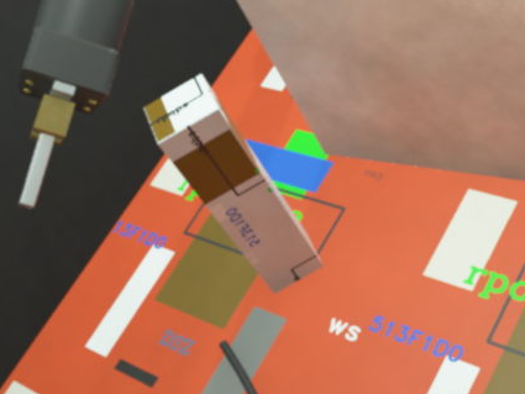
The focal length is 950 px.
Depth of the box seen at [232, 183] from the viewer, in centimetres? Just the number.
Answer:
65.1
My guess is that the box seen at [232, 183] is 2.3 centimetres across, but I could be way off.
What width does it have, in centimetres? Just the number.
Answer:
4.7
